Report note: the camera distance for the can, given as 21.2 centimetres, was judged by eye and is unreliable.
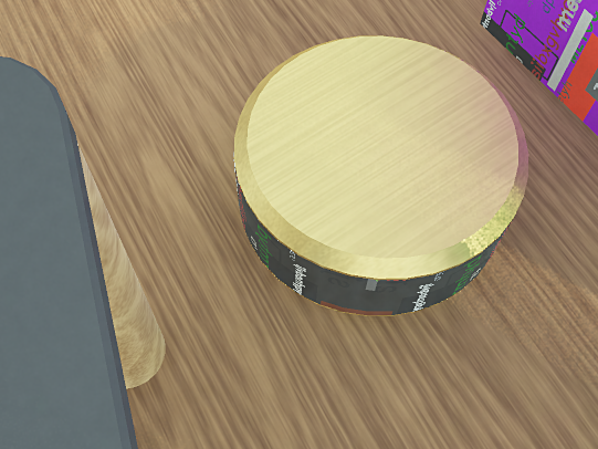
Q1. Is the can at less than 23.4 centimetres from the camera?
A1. Yep

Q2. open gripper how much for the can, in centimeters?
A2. About 8.2 centimetres.

